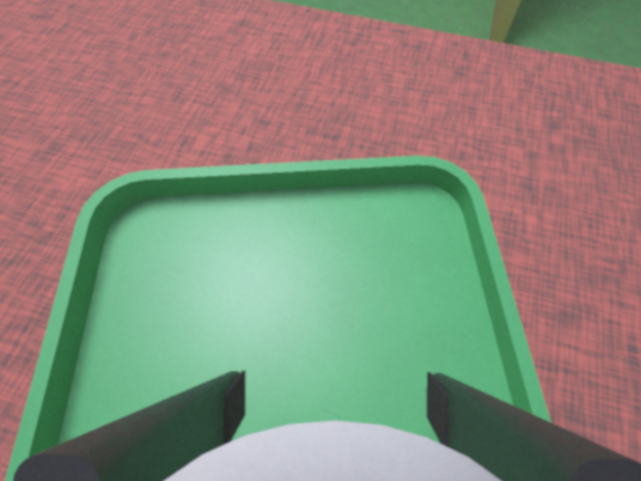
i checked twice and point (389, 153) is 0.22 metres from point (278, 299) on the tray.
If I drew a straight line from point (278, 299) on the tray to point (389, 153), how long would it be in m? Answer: 0.22 metres
